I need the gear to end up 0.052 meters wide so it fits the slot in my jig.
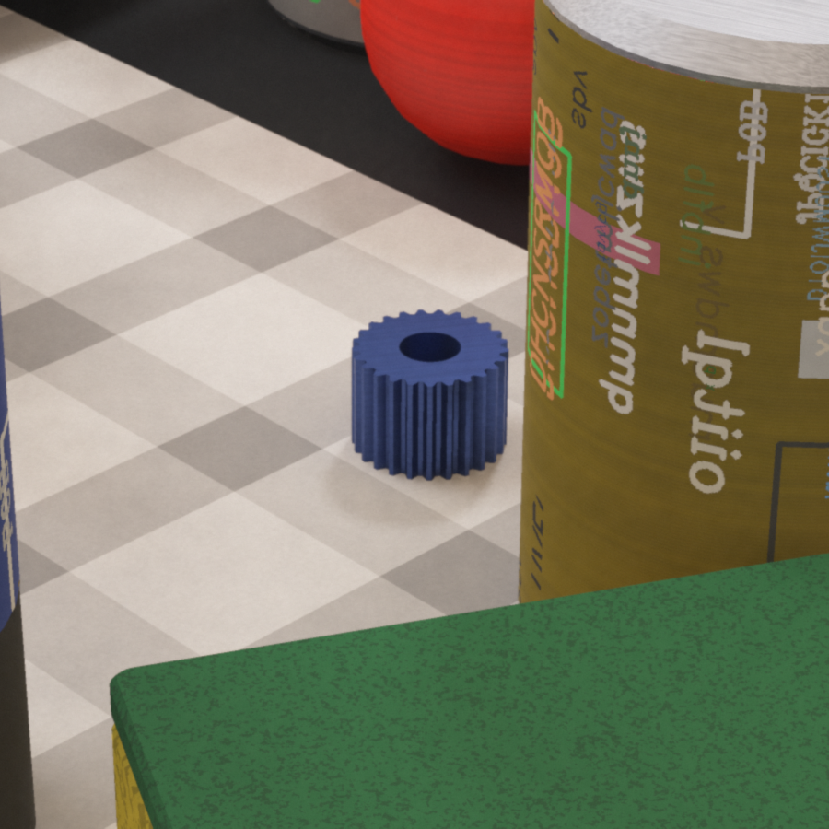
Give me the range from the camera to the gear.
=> About 0.5 meters
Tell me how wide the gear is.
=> About 0.026 meters
